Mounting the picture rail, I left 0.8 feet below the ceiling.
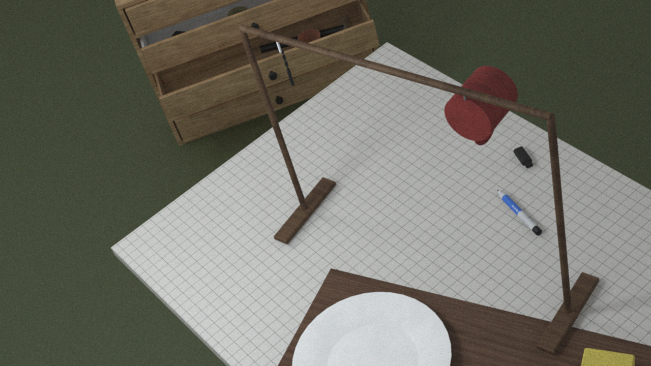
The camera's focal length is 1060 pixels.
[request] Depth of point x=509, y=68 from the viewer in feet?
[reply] 11.4
